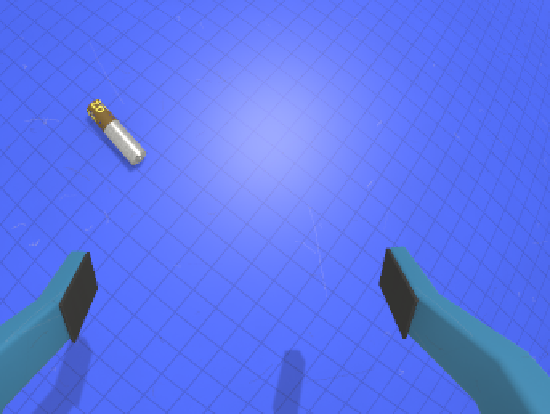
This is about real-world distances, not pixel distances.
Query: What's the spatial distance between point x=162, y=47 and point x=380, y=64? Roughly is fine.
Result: ~15 cm.
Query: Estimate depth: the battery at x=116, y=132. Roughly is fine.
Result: ~21 cm.
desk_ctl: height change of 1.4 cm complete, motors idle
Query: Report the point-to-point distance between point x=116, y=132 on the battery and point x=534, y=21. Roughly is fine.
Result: ~40 cm.
